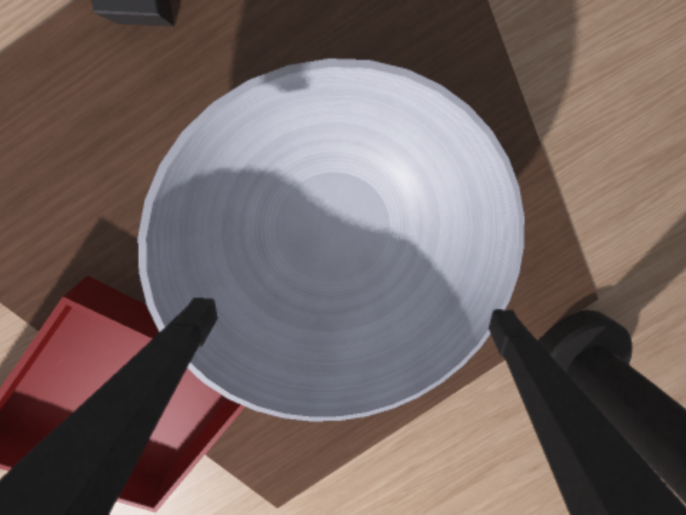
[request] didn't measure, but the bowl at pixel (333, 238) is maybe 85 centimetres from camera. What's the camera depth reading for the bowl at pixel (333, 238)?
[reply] Approximately 25.1 centimetres.
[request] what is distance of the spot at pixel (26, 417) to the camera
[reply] Roughly 26.9 centimetres from the viewpoint.
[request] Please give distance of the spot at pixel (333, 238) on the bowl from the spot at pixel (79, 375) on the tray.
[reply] About 19.2 centimetres apart.
